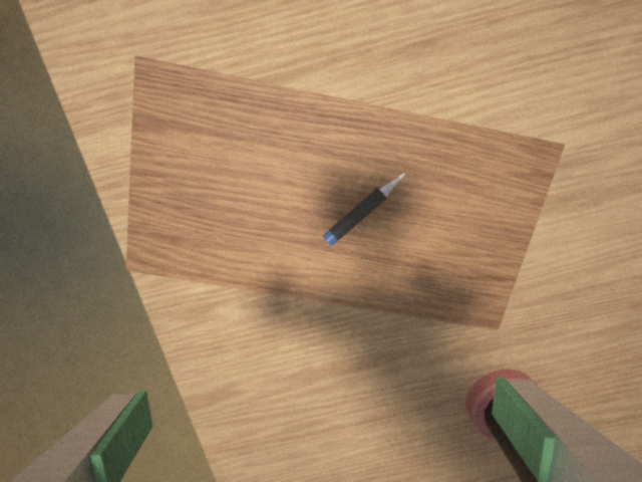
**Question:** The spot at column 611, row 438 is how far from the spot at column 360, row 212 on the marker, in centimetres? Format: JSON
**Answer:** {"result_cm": 45.1}

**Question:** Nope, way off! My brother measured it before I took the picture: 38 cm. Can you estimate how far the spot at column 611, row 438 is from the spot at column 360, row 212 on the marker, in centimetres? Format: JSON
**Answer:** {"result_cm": 38}

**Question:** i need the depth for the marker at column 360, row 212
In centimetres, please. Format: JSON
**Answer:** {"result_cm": 28.5}

